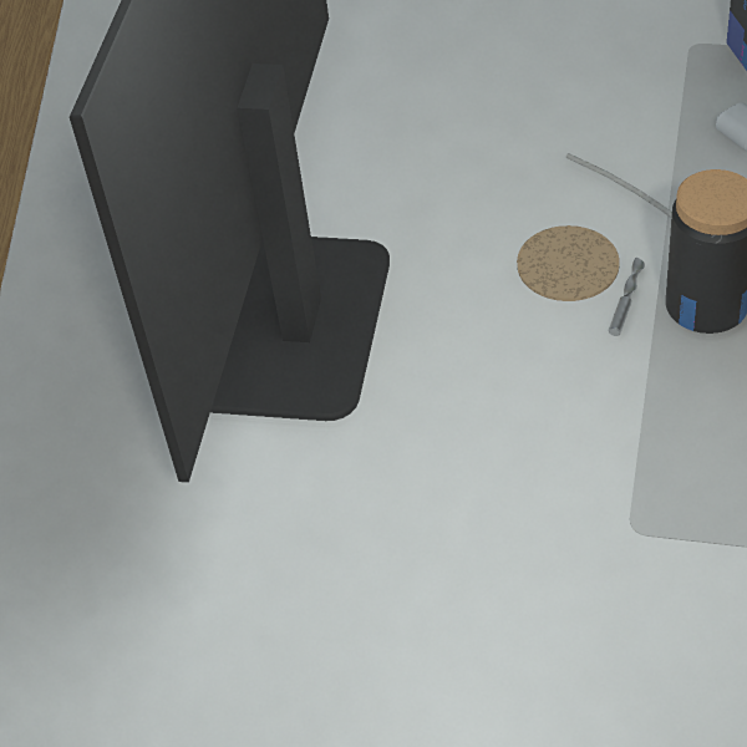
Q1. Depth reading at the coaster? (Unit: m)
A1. 1.5 m

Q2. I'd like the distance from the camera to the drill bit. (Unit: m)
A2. 1.45 m

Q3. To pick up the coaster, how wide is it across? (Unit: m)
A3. 0.1 m

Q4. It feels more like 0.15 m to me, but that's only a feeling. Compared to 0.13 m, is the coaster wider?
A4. no

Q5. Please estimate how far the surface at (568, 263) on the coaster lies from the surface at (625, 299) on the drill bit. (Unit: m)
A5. 0.08 m

